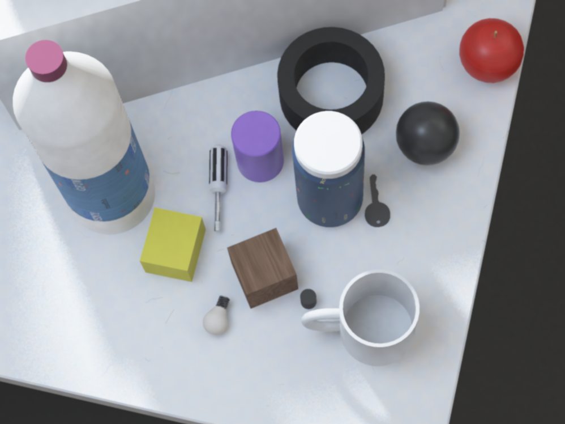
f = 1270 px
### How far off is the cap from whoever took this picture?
1252 millimeters

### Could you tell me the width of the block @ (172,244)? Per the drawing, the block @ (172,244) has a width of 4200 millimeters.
I think there's been a mix-up: it looks like 54 millimeters, not 4200 millimeters.

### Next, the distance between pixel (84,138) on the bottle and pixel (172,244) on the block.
205 millimeters

